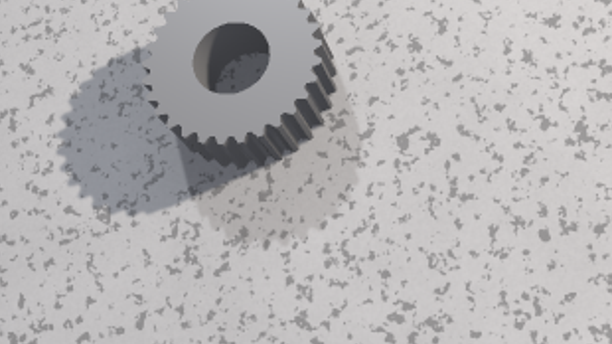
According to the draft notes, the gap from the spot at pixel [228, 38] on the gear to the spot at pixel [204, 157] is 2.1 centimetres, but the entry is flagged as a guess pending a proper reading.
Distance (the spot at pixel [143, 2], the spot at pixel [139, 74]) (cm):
1.7
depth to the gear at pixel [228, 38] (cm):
19.9
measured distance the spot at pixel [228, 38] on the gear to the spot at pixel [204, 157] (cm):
2.4
